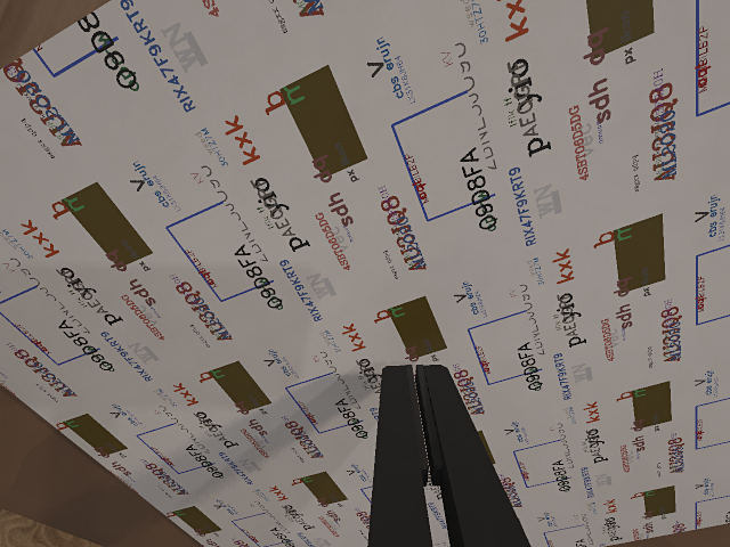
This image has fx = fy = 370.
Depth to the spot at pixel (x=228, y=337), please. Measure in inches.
3.7 inches or so.
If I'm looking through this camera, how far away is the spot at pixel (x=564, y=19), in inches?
About 2.4 inches.
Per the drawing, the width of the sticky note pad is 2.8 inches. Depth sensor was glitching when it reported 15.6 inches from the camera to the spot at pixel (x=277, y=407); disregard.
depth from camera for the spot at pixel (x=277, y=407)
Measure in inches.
It's about 4.2 inches away.
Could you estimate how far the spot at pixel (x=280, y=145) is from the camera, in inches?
2.8 inches.
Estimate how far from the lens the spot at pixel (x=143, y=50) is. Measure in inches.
It's about 2.5 inches away.
